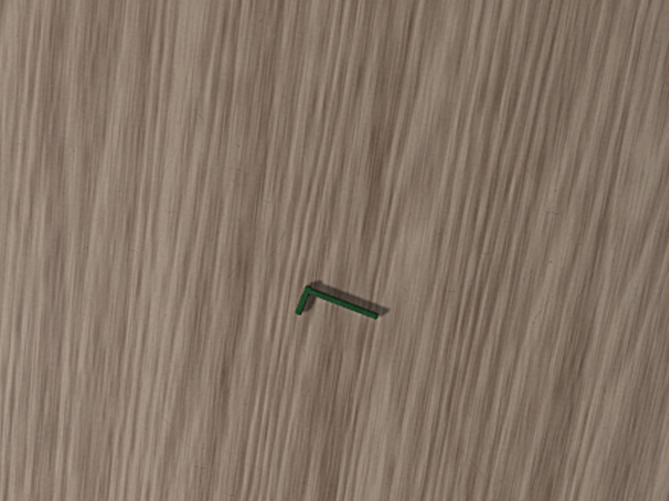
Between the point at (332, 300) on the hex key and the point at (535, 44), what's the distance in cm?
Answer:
15.8 centimetres.
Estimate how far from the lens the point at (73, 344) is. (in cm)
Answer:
34.9 centimetres.
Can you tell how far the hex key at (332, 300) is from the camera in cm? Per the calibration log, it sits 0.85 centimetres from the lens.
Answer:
I think there's been a mix-up: it looks like 34.3 centimetres, not 0.85 centimetres.
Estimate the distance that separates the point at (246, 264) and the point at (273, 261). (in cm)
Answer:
1.4 centimetres.
